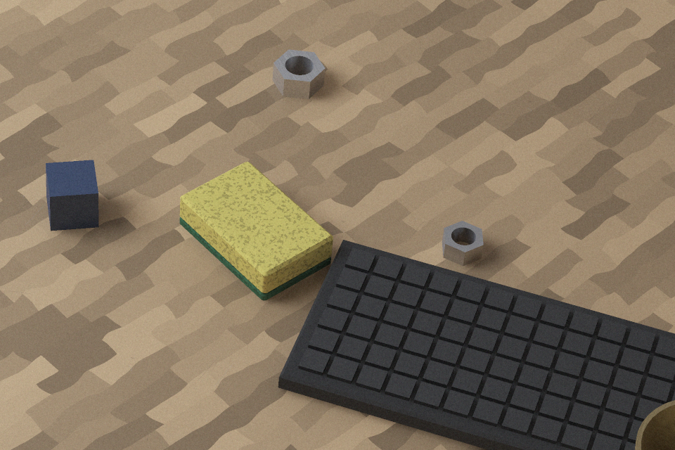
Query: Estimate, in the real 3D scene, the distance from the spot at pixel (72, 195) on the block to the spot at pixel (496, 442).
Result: 1.1 feet
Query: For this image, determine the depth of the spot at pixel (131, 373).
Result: 4.9 feet
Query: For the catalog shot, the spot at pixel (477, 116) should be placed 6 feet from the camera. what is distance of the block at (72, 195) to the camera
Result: 5.1 feet
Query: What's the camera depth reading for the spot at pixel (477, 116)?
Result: 5.5 feet
